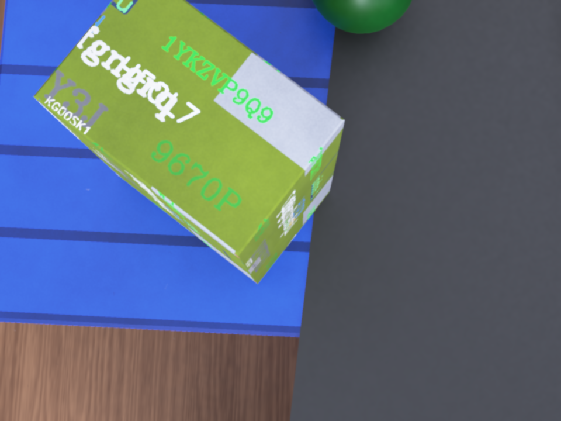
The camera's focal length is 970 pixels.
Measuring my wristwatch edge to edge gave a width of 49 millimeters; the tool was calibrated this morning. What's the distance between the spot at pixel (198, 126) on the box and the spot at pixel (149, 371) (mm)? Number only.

1049

